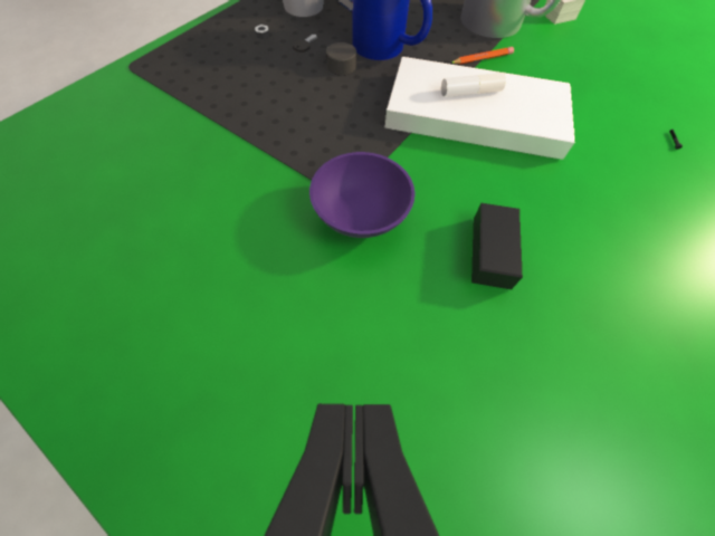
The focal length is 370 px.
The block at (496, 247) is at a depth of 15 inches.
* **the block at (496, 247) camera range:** 15 inches.
